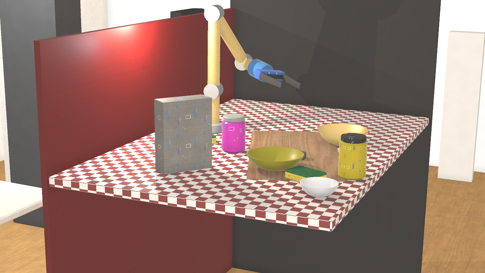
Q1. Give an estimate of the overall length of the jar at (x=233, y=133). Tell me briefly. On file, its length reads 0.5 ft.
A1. From what you told me, 0.5 ft.

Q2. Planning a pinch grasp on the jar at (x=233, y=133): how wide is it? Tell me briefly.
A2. 0.3 ft

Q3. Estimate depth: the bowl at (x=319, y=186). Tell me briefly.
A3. 8.4 ft.

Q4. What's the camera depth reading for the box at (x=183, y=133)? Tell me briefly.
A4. 8.9 ft from the camera.

